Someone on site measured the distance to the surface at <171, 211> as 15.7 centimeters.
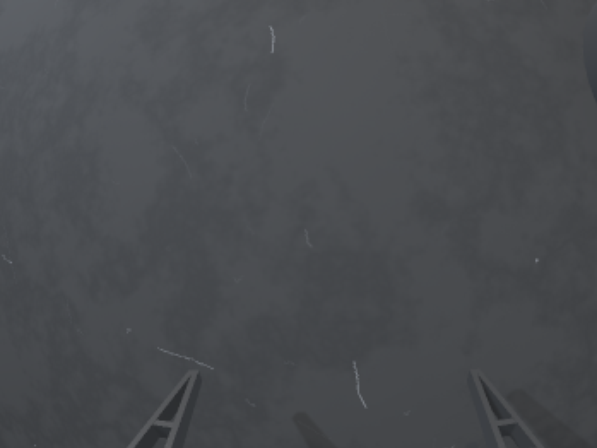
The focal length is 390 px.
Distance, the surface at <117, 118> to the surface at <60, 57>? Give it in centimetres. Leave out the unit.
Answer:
6
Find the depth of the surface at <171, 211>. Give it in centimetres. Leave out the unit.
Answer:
15.7
